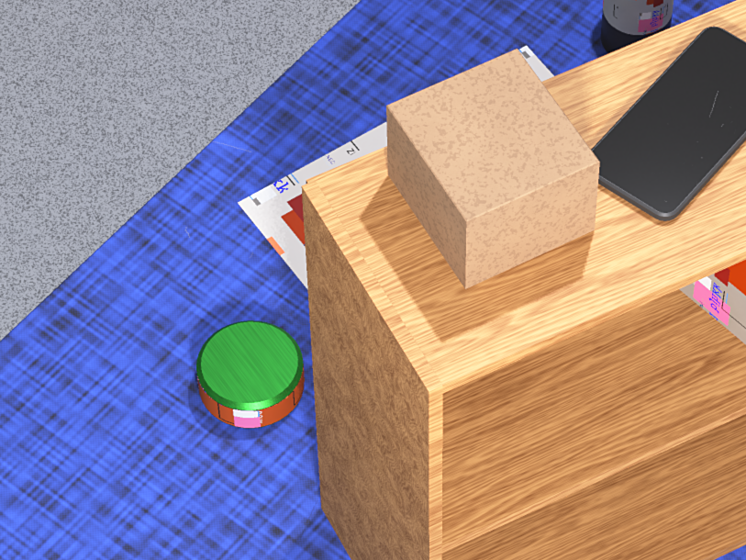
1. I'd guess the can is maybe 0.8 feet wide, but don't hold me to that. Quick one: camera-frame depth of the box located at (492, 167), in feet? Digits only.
6.3
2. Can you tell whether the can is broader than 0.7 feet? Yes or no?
No
